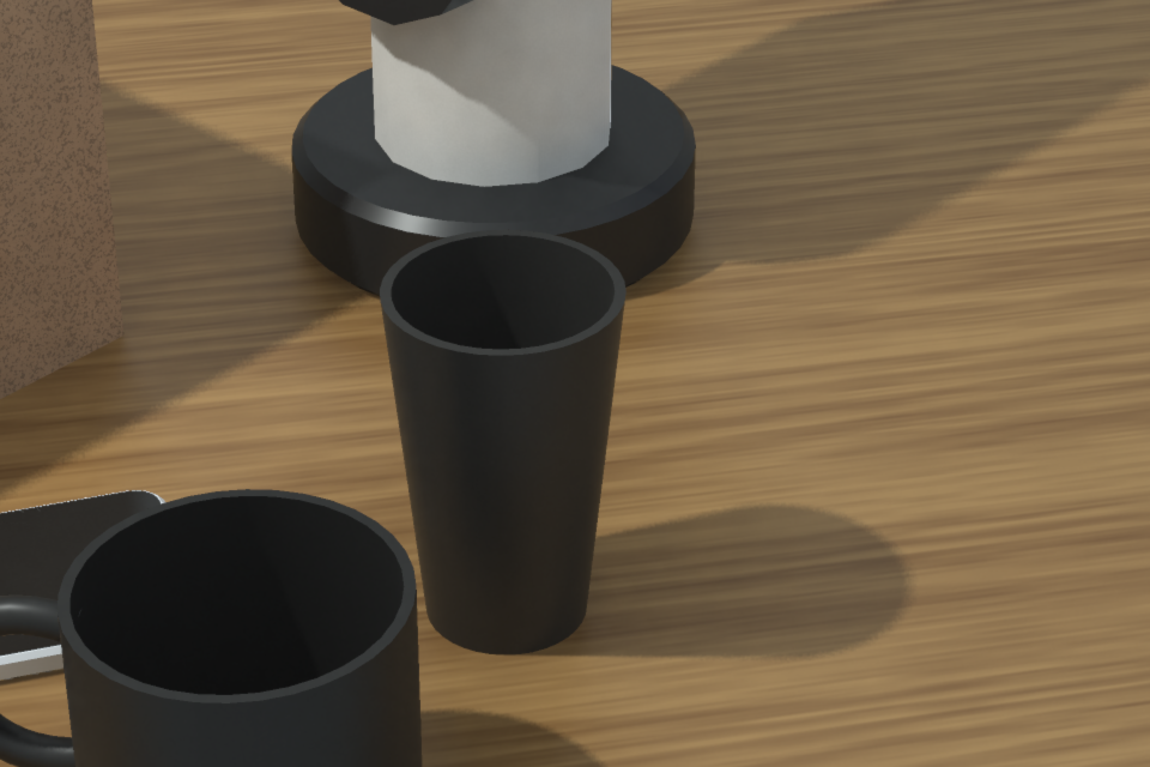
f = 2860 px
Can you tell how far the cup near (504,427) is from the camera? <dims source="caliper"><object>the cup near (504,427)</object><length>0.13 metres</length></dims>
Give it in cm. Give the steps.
Physical size ≈ 13.0 cm (your figure)
Opposite edges: (459, 645), (510, 230)
Size in the image = √((510 − 459)² + (645 − 230)²) = 418 px
Distance = focal length × physical size / size in the image = 2860 × 13.0 / 418 = 88.9 cm
